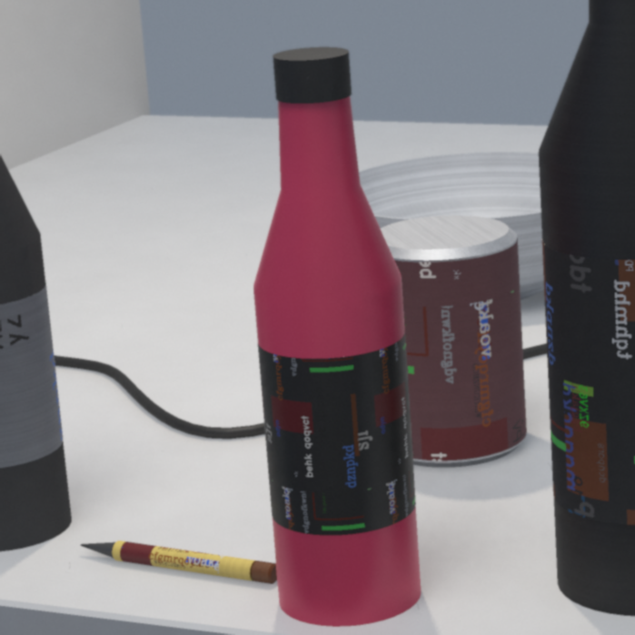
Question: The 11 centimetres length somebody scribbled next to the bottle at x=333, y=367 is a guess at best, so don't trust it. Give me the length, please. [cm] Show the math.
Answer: Distance from the camera ~ 86.3 cm
Edge pixels: (309, 47), (353, 625)
Span in the image = sqrt((353 - 309)**2 + (625 - 47)**2) = 580 px
Focal length ~ 2160 px
True span = distance from the camera * span in the image / focal length = 86.3 * 580 / 2160 = 23.2 cm
